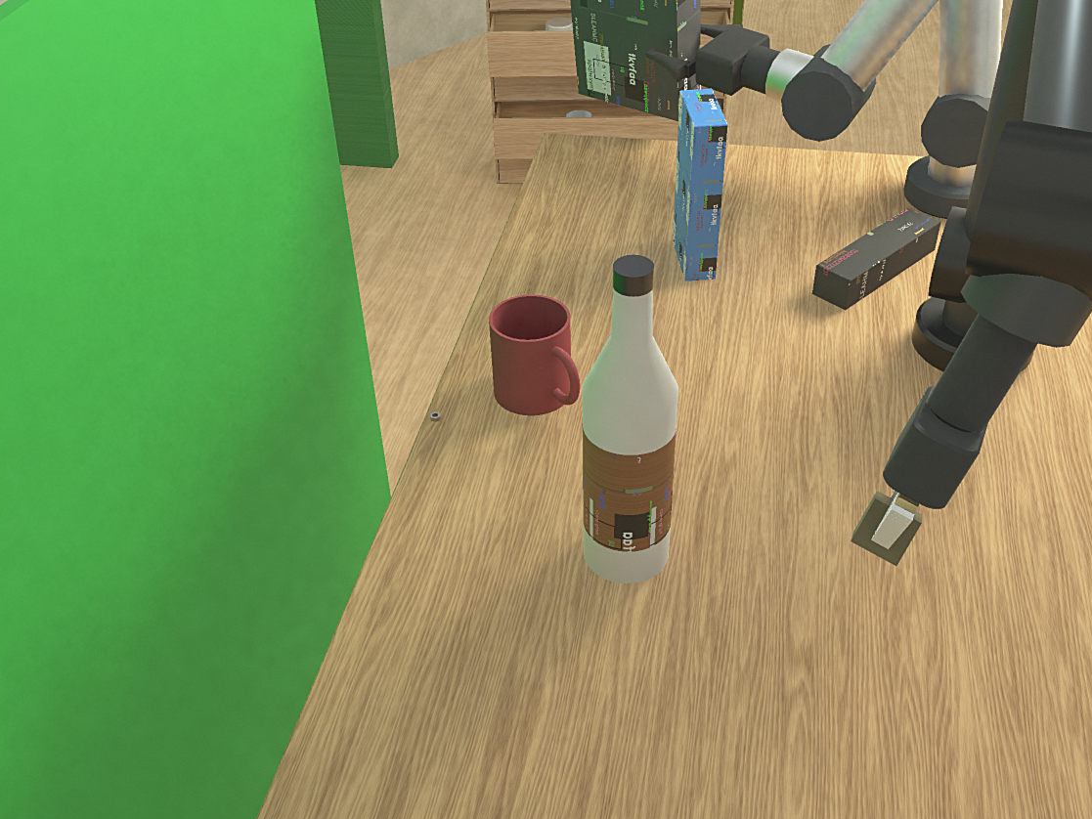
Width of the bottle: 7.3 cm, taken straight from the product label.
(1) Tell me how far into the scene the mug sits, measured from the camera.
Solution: 115.4 cm.
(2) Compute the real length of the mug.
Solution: 12.5 cm.
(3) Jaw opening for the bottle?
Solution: 7.3 cm.
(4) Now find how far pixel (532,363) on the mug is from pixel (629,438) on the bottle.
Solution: 26.4 cm.
